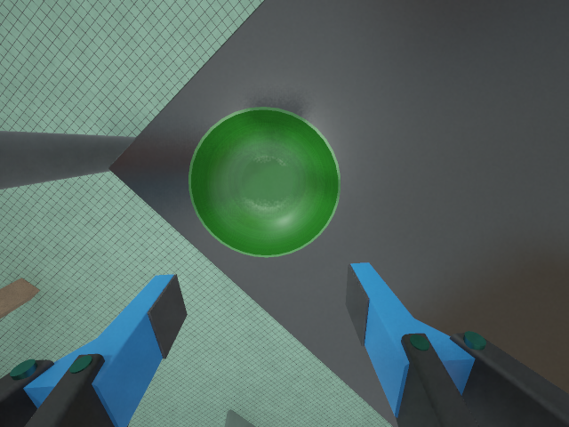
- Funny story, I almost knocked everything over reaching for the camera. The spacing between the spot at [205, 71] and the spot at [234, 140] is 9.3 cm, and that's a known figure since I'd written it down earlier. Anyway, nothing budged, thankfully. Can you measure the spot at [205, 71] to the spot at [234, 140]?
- 9.3 cm.
